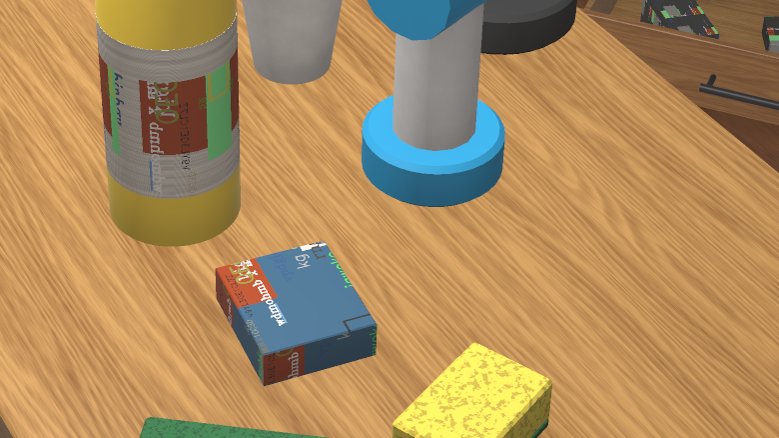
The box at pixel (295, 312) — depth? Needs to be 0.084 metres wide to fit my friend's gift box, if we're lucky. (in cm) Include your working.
Real span ~ 7.9 cm
Edge pixels: (233, 329), (358, 294)
Span in pixels = sqrt((358 - 233)**2 + (329 - 294)**2) = 130 px
Focal length ~ 1920 px
Depth = focal length * real span / span in pixels = 1920 * 7.9 / 130 = 116.7 cm
